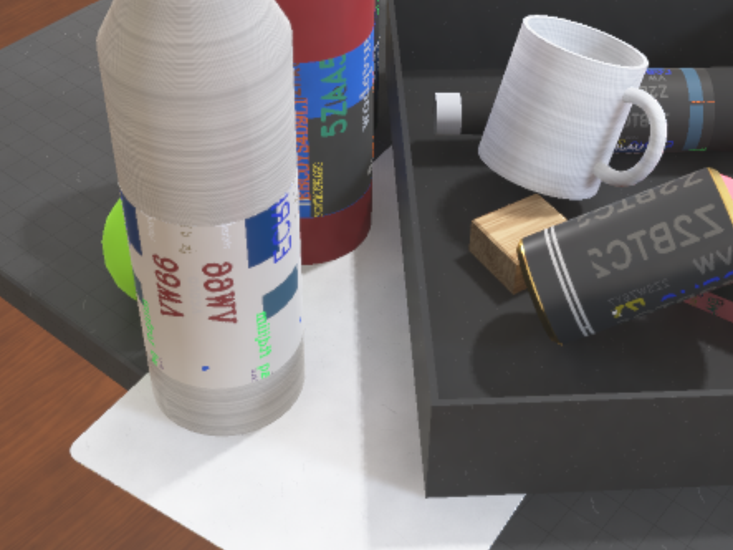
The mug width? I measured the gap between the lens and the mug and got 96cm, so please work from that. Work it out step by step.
Distance = 96.0 cm (given)
Endpoints: (499, 87), (663, 145)
Size in the image = √((663 − 499)² + (145 − 87)²) = 174 px
Focal length ≈ 1210 px
Actual size = distance × size in the image / focal length = 96.0 × 174 / 1210 = 13.8 cm
